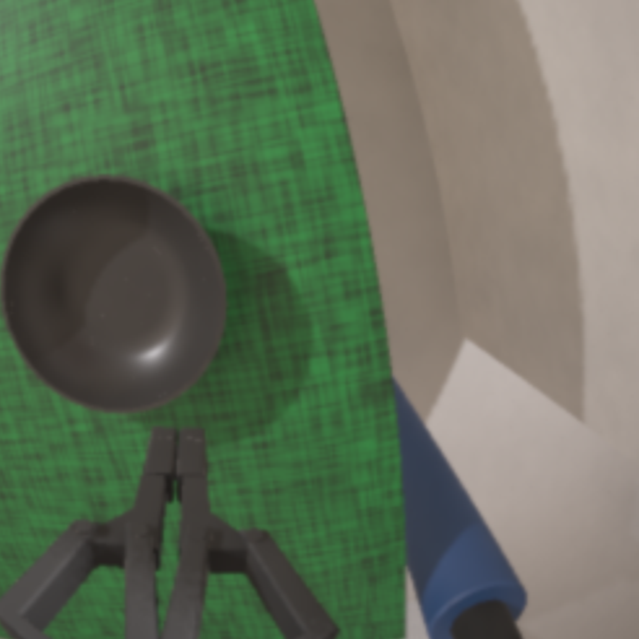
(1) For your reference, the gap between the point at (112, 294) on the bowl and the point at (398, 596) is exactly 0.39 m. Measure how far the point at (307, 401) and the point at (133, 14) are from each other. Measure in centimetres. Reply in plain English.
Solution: The 3D distance between the point at (307, 401) and the point at (133, 14) comes to 33.2 cm.
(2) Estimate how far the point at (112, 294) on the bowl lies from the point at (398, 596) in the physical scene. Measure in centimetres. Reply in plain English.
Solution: As the crow flies, the point at (112, 294) on the bowl to the point at (398, 596) is 39 cm.
